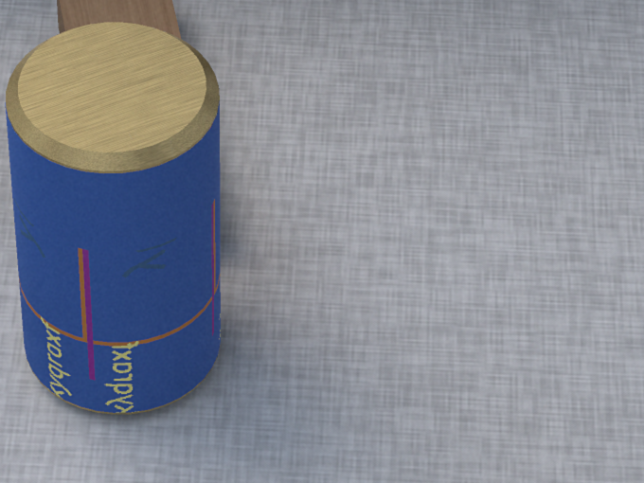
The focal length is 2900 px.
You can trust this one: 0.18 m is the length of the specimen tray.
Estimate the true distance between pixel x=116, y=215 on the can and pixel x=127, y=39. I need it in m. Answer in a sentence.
The distance is about 0.059 m.
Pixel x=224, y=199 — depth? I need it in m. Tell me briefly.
Approximately 1.028 m.
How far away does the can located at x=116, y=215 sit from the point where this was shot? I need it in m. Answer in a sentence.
It's roughly 0.885 m from the lens.
